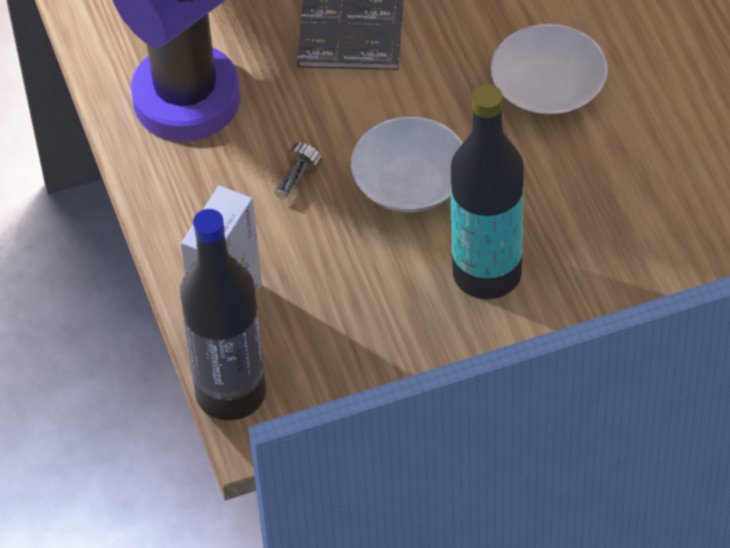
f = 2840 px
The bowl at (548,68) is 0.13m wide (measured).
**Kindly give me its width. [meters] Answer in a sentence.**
No need to estimate: it's 0.13m.

